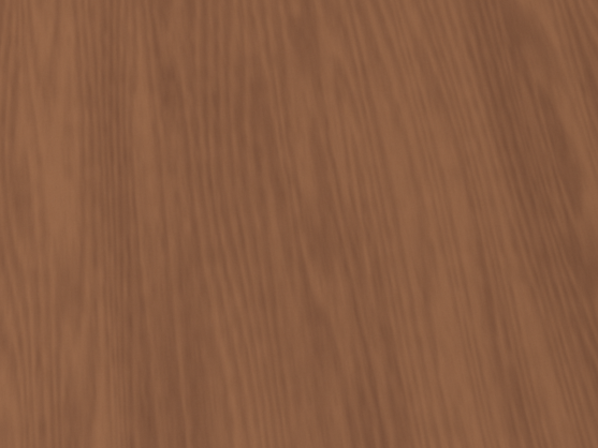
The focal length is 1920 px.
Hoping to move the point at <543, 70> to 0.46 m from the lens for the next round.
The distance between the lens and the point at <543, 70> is 0.88 m.
